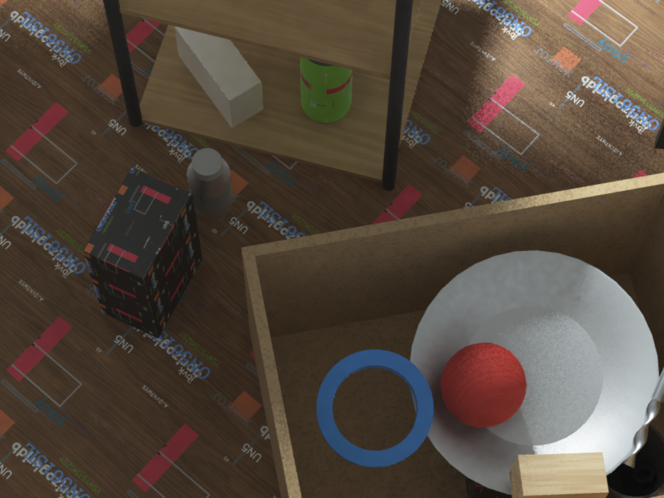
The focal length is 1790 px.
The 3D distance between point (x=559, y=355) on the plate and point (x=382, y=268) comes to 0.18 metres.
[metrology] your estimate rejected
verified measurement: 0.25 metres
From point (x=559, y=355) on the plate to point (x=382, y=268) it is 0.25 metres.
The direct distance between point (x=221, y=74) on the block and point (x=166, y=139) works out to 0.14 metres.
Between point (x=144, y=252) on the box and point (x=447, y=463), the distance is 0.5 metres.
